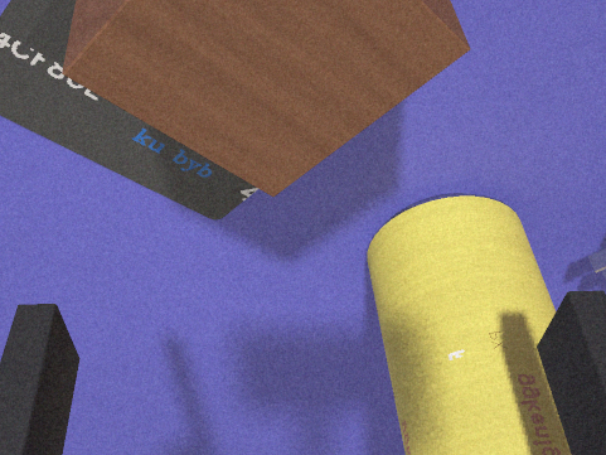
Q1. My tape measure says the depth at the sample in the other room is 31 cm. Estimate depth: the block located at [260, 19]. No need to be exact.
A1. ~11 cm

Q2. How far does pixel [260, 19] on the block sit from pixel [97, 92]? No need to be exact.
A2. ~3 cm

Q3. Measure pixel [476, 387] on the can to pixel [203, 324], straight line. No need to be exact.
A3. ~13 cm

